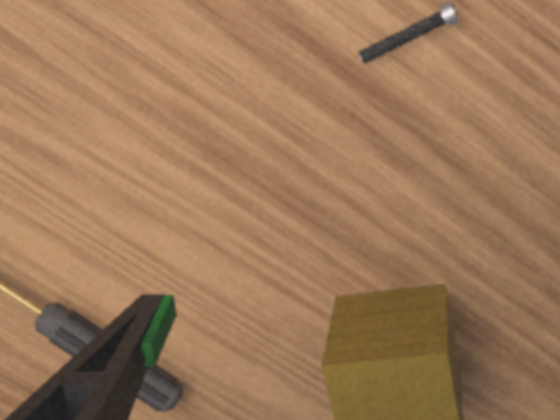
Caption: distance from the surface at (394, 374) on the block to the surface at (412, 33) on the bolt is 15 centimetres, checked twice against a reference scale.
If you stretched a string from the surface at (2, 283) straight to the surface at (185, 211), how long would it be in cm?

10.2 centimeters.

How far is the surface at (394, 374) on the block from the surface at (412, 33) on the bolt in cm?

15 centimeters.

